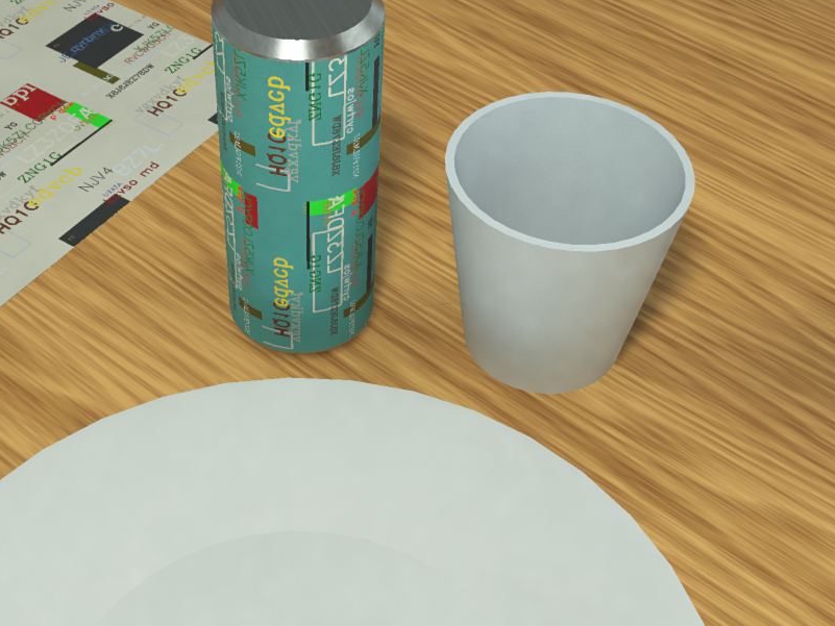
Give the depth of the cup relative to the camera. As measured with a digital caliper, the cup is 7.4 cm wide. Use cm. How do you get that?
True size: about 7.4 cm (your figure)
Edges: (448, 188), (650, 285)
Size in pixels = sqrt((650 - 448)^2 + (285 - 188)^2) = 224 px
Focal length: about 1390 px
Distance = focal length * true size / size in pixels = 1390 * 7.4 / 224 = 45.9 cm
